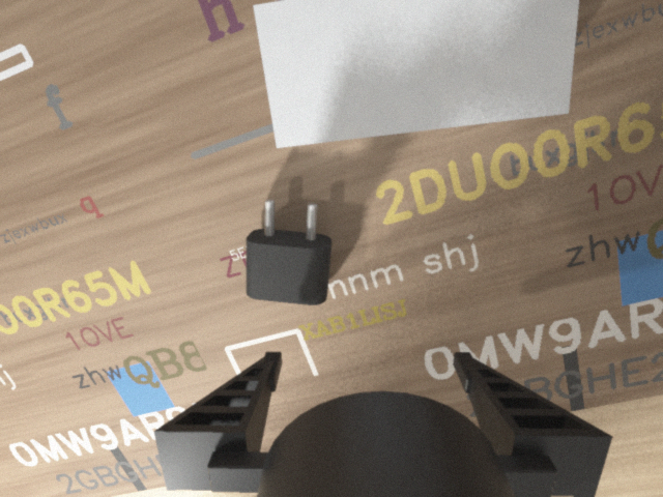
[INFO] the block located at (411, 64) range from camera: 11.6 cm
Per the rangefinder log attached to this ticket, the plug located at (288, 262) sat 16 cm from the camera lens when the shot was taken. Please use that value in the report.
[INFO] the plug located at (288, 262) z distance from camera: 16 cm
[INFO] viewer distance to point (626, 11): 13.7 cm
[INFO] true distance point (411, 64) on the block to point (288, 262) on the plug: 8.9 cm
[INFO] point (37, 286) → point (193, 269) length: 8.7 cm
